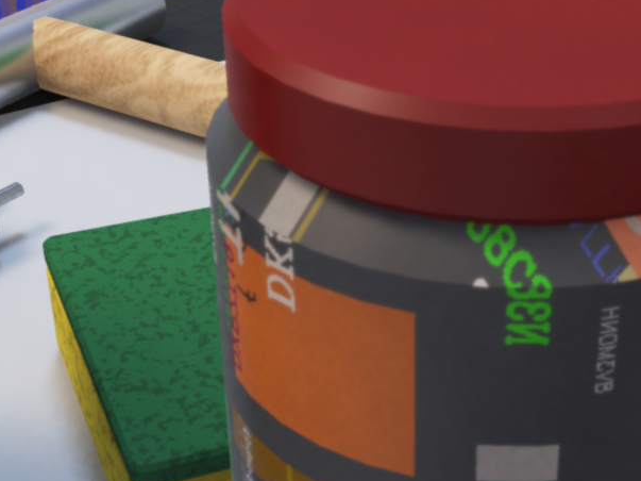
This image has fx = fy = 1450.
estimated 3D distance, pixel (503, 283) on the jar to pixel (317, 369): 2.9 cm
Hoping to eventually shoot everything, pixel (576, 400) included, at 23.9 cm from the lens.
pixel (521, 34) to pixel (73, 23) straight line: 34.9 cm
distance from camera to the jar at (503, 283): 16.3 cm
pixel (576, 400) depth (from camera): 17.1 cm
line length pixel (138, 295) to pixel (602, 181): 19.4 cm
